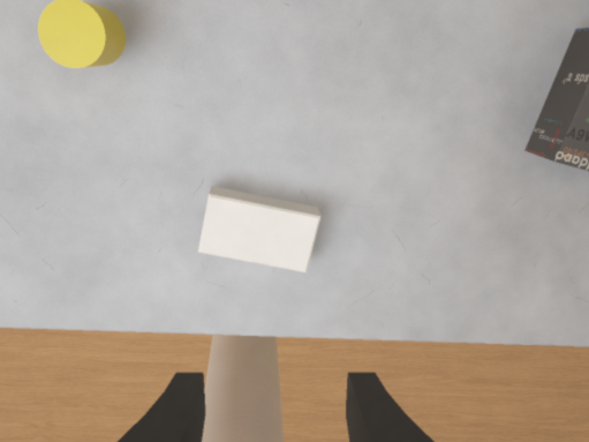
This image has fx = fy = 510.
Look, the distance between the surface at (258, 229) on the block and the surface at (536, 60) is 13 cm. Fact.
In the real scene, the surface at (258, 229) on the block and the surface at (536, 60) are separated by 13 cm, point to point.
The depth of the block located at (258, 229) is 20.6 cm.
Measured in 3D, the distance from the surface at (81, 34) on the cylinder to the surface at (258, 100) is 7 cm.
